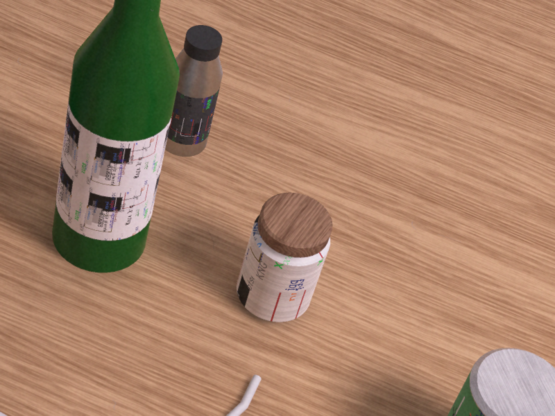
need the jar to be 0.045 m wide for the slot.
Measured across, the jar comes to 0.059 m.
